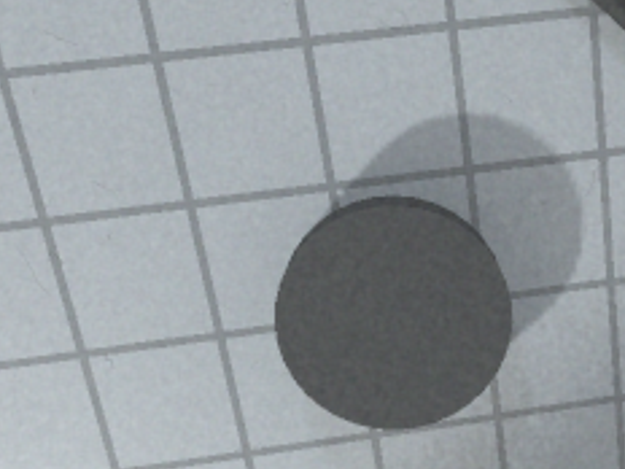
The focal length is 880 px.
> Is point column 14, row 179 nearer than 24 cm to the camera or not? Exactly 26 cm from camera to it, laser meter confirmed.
no
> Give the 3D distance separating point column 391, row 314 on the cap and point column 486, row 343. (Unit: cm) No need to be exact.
3
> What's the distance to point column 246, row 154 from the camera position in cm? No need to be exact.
25
